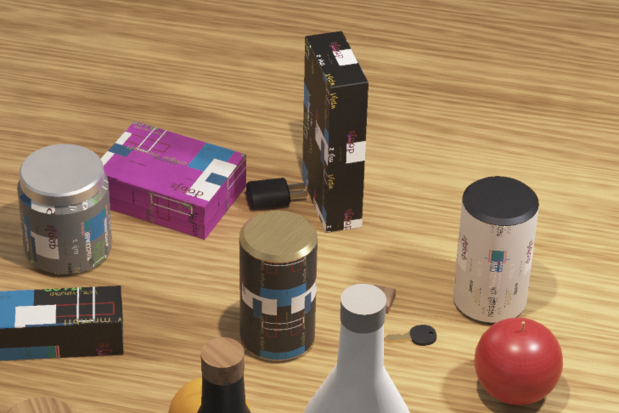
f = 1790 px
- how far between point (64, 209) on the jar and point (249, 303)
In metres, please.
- About 0.2m
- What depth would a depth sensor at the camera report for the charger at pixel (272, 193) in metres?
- About 1.7m
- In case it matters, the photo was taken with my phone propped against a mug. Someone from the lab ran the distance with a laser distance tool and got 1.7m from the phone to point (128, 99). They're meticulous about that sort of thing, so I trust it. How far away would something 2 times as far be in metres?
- 3.4m
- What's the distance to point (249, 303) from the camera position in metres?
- About 1.4m
